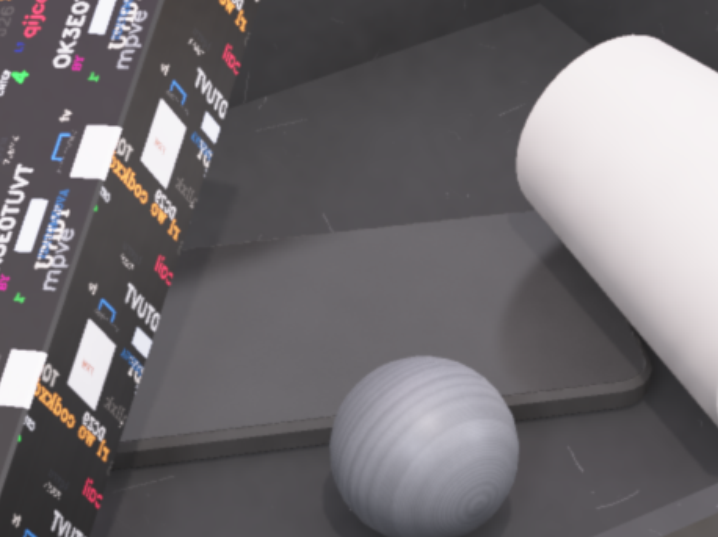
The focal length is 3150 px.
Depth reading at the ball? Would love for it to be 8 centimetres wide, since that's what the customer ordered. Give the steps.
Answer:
Physical size ≈ 4.2 cm
Opposite edges: (341, 409), (508, 492)
Size in the image = √((508 − 341)² + (492 − 409)²) = 186 px
Distance = focal length × physical size / size in the image = 3150 × 4.2 / 186 = 71.1 cm
